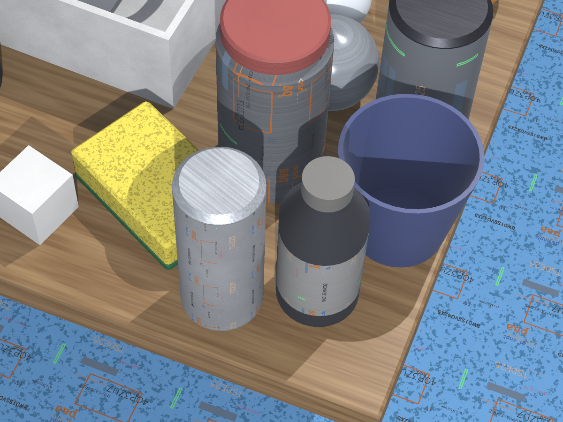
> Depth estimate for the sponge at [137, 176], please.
0.871 m
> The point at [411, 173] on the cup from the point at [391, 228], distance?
0.083 m
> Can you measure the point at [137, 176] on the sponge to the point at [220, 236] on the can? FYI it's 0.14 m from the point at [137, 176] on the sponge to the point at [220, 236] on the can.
0.14 m
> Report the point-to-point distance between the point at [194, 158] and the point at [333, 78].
0.168 m
